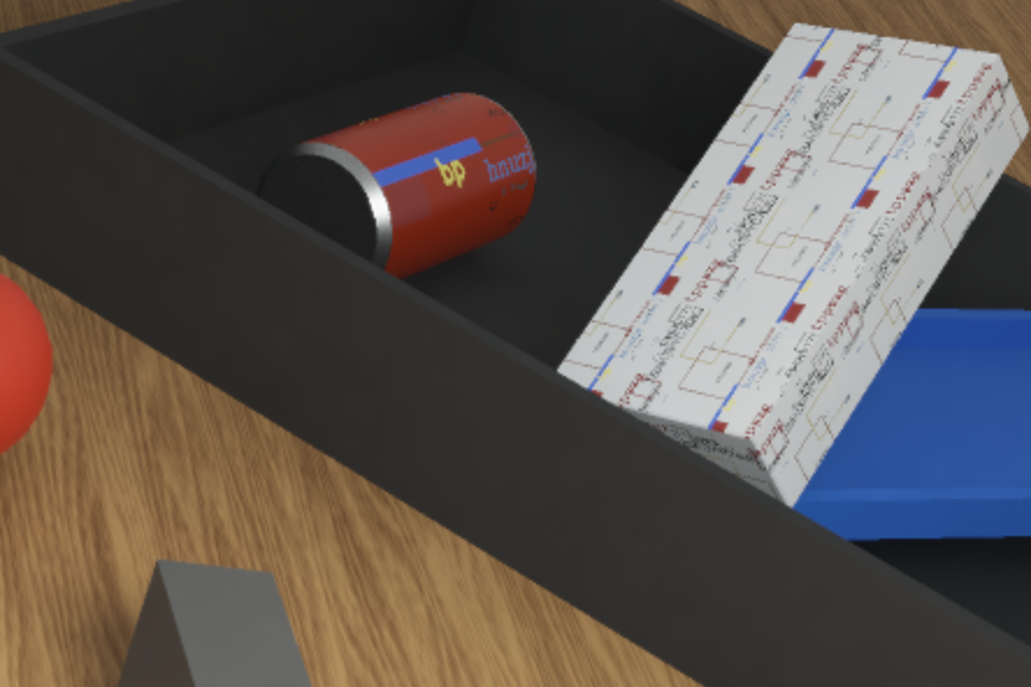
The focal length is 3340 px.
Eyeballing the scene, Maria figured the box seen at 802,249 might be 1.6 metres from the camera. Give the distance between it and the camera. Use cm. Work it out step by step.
Real span ≈ 10.3 cm
Edge pixels: (700, 164), (921, 302)
Span in pixels = √((921 − 700)² + (302 − 164)²) = 261 px
Depth = focal length × real span / span in pixels = 3340 × 10.3 / 261 = 131.8 cm
